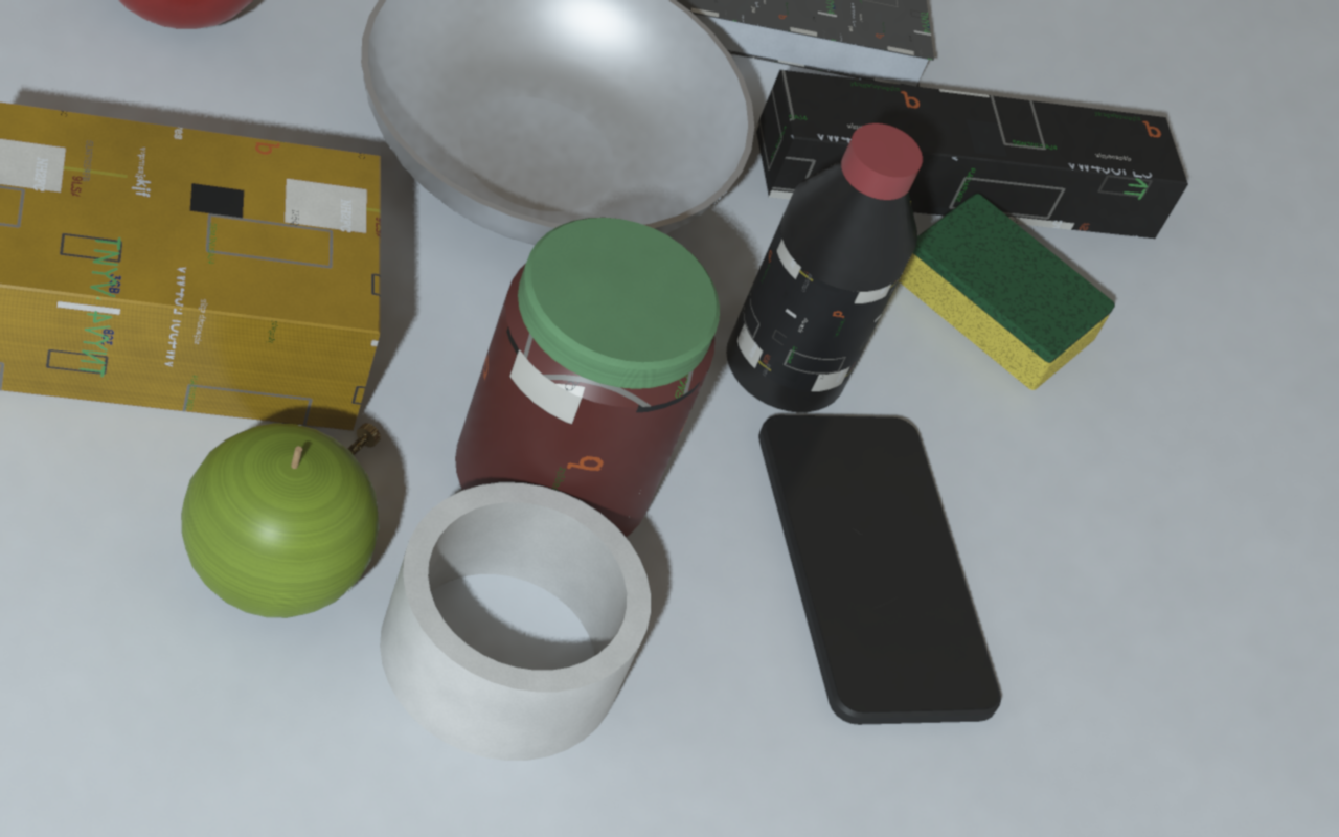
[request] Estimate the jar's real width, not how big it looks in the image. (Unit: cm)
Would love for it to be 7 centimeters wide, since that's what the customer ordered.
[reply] Around 8 centimeters, I'd say.
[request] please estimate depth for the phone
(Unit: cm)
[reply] It's 103 centimeters away.
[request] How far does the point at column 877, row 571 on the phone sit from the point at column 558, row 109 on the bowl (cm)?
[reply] The distance is about 28 centimeters.
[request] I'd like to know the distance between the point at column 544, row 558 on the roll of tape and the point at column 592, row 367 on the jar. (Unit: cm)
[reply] 10 centimeters
